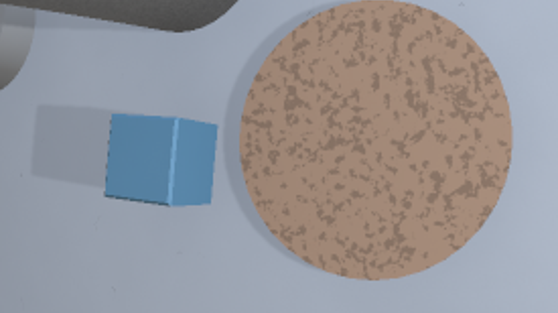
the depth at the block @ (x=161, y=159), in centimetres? Approx. 18.7 cm.
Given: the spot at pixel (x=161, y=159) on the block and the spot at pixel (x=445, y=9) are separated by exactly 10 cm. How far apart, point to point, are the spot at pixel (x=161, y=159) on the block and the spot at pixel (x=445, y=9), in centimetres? 10 cm.
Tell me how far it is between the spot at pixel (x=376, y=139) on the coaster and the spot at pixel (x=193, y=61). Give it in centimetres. Approx. 7.4 cm.
